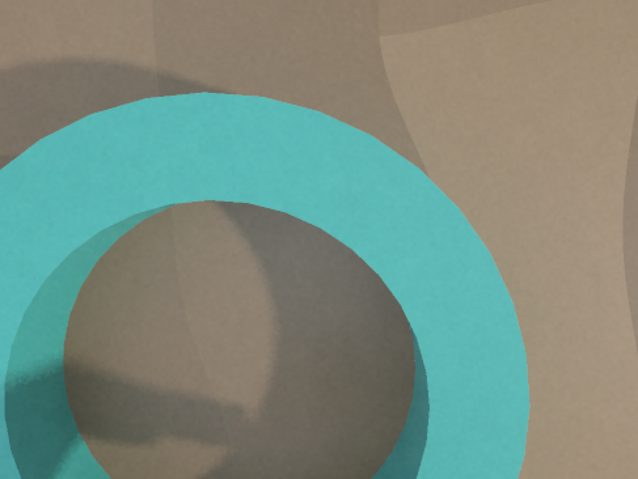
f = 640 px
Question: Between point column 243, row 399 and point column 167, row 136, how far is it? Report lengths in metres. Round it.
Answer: around 0.06 m

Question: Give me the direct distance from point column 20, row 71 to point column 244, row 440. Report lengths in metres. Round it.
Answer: around 0.09 m

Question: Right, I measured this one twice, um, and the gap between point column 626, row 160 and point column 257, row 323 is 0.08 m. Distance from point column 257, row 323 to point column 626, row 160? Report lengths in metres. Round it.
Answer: 0.08 m

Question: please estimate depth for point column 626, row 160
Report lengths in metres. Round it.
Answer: around 0.12 m

